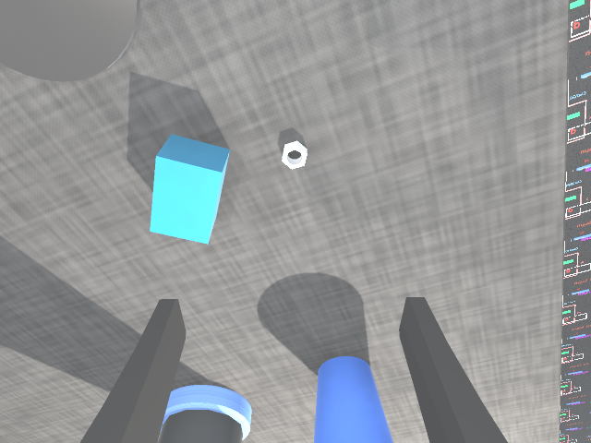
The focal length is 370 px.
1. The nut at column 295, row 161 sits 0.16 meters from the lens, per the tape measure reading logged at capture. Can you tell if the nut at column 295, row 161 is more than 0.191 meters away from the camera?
no
